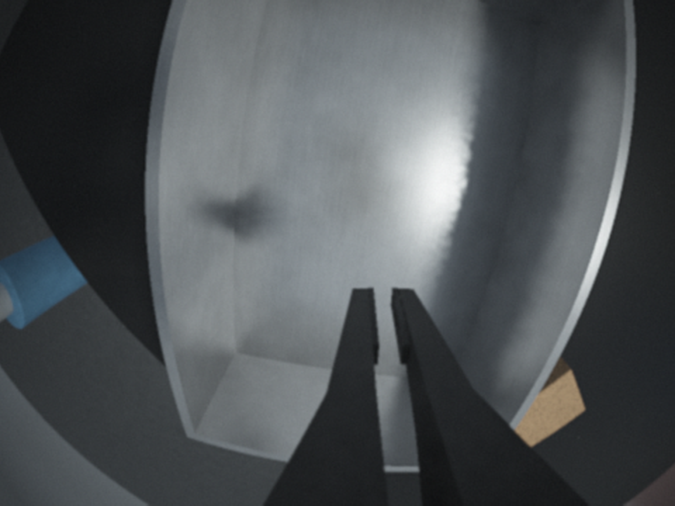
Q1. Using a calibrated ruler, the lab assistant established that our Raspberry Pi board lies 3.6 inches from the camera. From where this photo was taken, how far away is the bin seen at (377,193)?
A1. The depth is 7 inches.

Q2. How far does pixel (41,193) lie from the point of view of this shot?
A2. The camera is 7.6 inches from pixel (41,193).

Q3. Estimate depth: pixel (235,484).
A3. Close to 74 inches.

